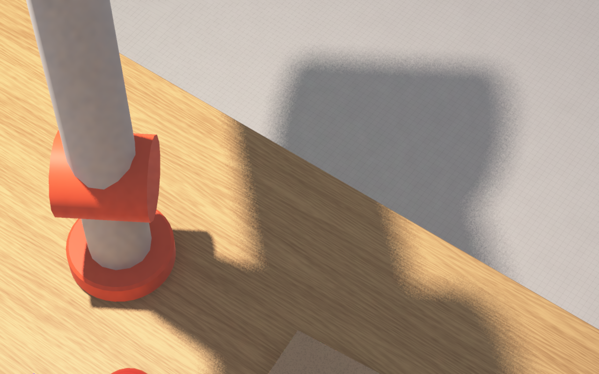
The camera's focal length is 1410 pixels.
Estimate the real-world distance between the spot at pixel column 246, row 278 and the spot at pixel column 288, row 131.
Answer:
They're about 96 centimetres apart.
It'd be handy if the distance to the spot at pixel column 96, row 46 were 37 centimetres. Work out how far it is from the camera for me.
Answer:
146 centimetres or so.
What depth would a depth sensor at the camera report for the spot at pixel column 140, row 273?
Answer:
I'd estimate 182 centimetres.
